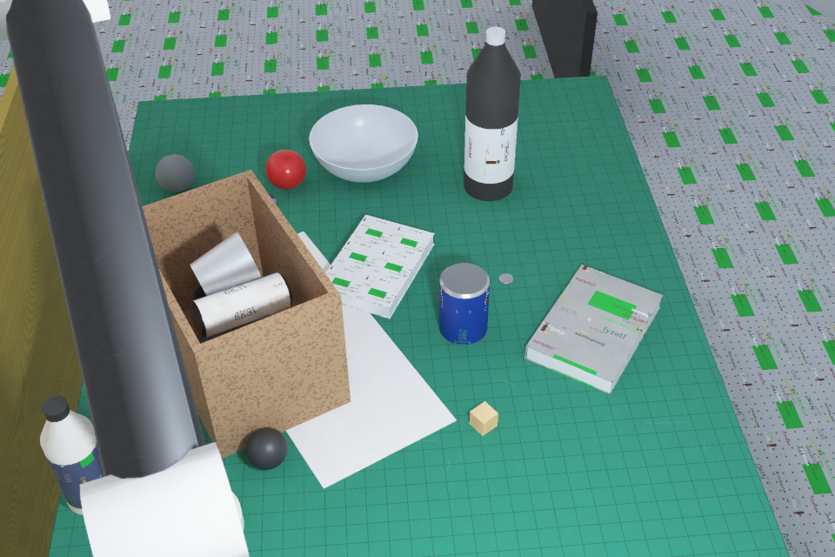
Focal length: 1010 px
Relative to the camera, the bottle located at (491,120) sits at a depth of 1.66 meters.
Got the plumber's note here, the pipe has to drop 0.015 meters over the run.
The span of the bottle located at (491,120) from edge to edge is 0.09 meters.
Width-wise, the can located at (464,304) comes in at 0.07 meters.
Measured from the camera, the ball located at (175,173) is 1.76 meters away.
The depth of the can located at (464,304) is 1.47 meters.
